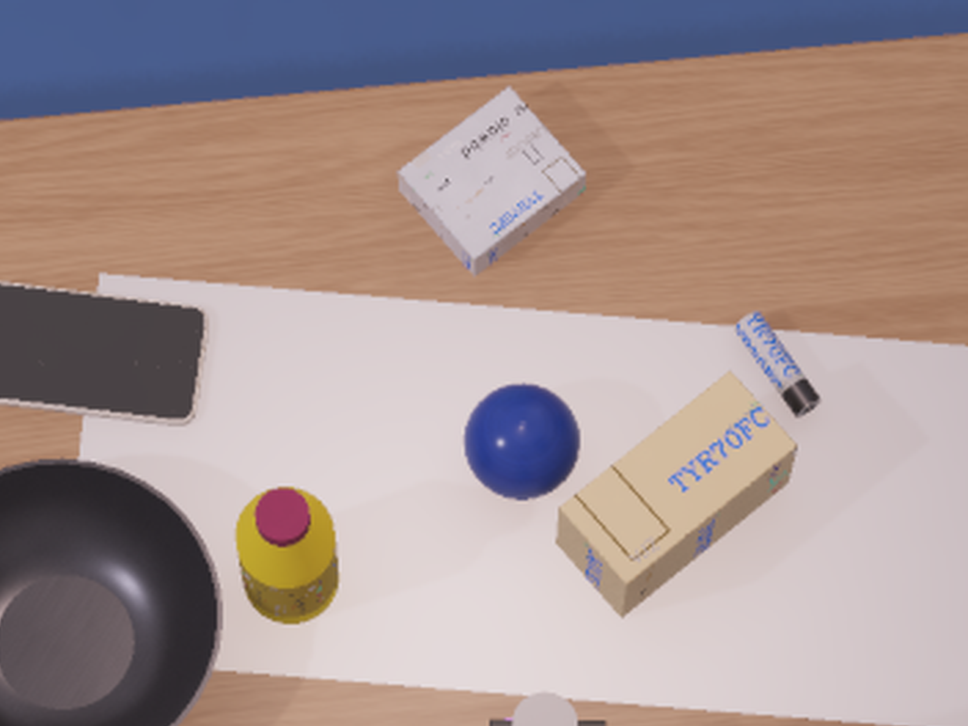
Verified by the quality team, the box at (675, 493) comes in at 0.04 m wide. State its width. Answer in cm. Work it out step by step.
Real size = 4.0 cm, as given
Answer: 4.0 cm
